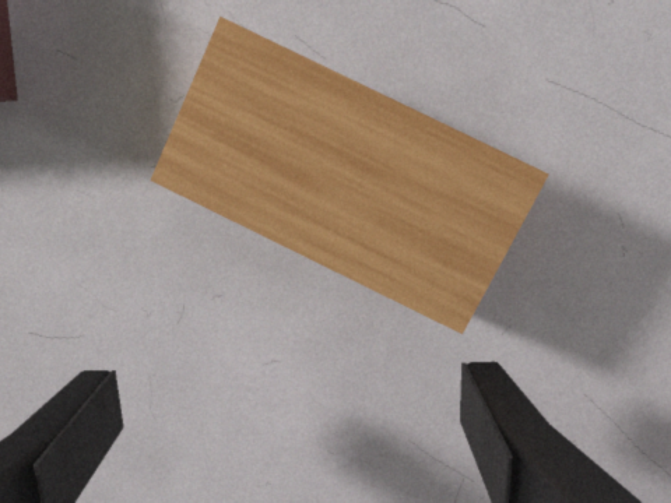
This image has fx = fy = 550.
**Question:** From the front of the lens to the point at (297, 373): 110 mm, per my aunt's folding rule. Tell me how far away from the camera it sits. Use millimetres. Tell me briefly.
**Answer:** Depth: 110 mm.

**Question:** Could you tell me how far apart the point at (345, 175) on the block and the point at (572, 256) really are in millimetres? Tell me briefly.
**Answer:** I get 48 mm.

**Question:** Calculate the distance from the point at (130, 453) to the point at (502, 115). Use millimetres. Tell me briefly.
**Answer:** I get 100 mm.

